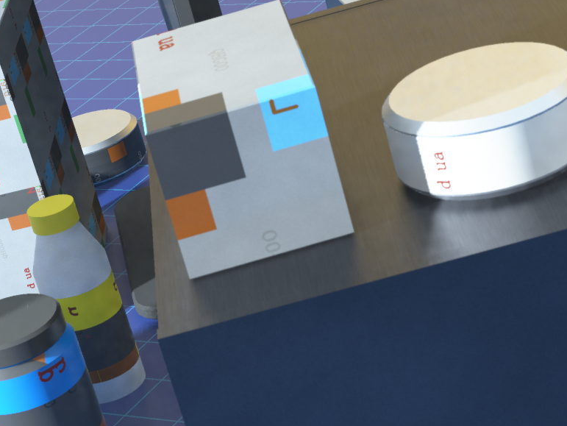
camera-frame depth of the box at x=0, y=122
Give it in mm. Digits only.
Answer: 1318
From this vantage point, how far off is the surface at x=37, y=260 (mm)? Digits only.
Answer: 1253
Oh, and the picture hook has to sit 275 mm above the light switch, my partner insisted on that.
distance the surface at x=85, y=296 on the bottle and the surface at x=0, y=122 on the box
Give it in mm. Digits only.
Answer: 144
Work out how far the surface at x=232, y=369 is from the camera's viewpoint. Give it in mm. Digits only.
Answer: 777
